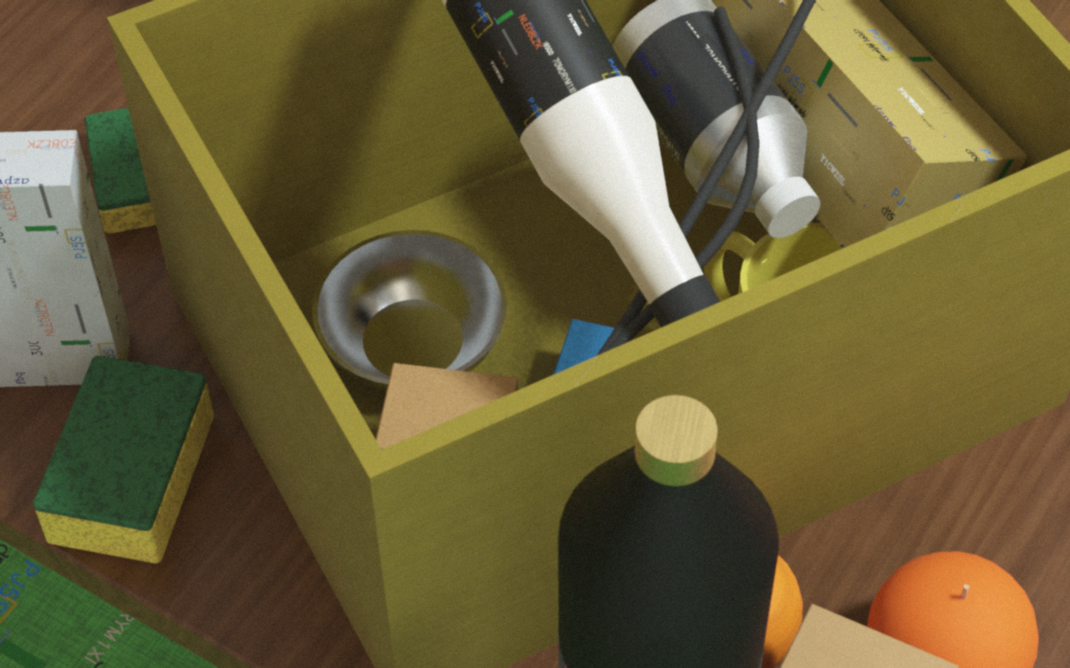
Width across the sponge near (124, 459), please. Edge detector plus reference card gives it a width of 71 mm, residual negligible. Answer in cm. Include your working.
Actual size: about 7.1 cm (your figure)
There's nothing to calculate: the width is 7.1 cm.
